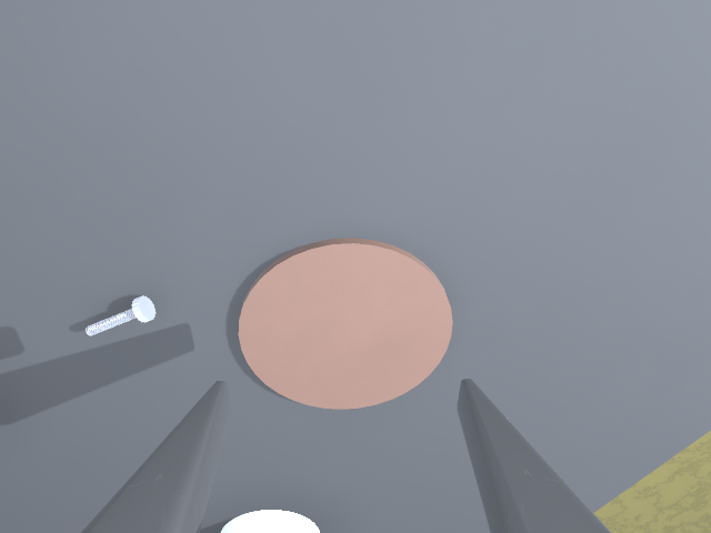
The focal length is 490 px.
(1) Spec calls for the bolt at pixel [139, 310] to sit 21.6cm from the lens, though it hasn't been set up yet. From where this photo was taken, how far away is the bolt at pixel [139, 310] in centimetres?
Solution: approx. 17.4 cm
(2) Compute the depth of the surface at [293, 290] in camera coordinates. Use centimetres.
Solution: approx. 18 cm
